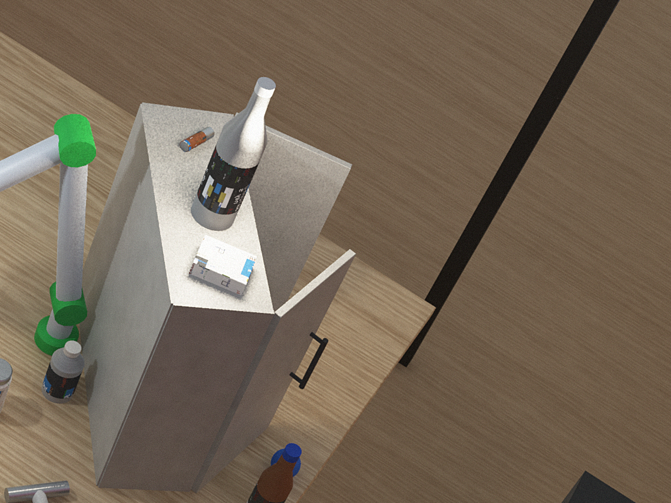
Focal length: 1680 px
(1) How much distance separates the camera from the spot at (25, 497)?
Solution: Around 290 centimeters.
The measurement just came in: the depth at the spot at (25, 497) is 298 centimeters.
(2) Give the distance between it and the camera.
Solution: 298 centimeters.
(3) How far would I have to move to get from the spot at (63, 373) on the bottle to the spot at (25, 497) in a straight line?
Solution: Around 25 centimeters.
